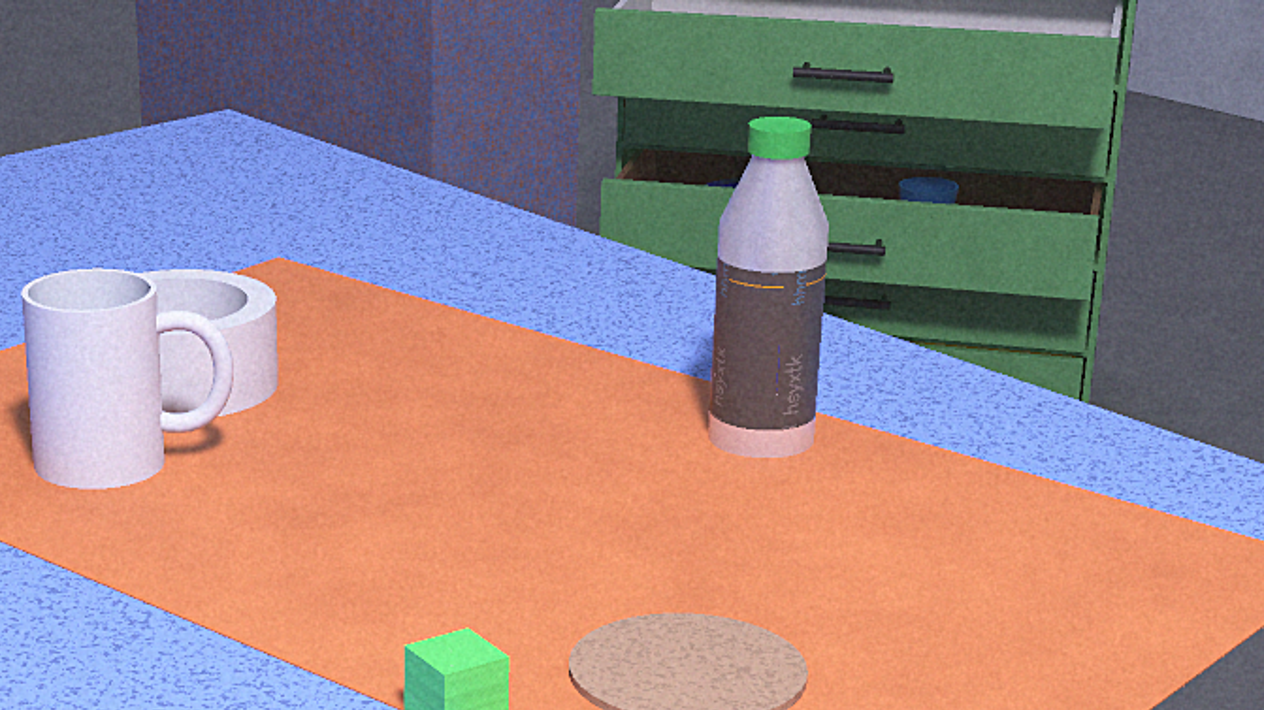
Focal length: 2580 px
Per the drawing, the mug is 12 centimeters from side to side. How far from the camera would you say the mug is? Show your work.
Real size = 12.0 cm (given)
Edges: (29, 383), (232, 368)
Size in the image = √((232 − 29)² + (383 − 368)²) = 204 px
Distance from the camera = focal length × real size / size in the image = 2580 × 12.0 / 204 = 151.8 cm
